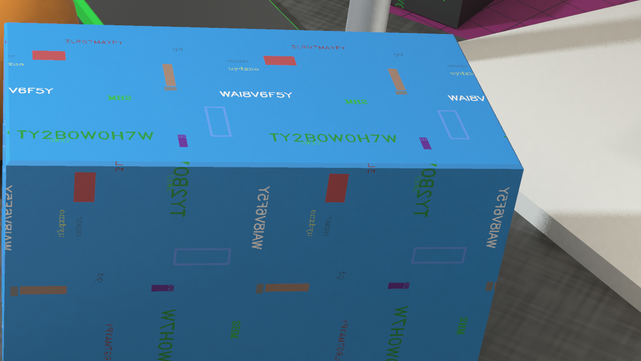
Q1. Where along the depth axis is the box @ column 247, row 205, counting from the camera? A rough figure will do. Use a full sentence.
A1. The box @ column 247, row 205 has a depth from the camera of 34 centimetres.

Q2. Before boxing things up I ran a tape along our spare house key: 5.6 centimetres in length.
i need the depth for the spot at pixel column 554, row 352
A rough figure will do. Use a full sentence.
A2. The spot at pixel column 554, row 352 is at a depth of 41 centimetres.

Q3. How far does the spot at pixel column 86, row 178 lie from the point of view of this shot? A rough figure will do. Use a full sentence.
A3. The distance from the camera to the spot at pixel column 86, row 178 is 33 centimetres.

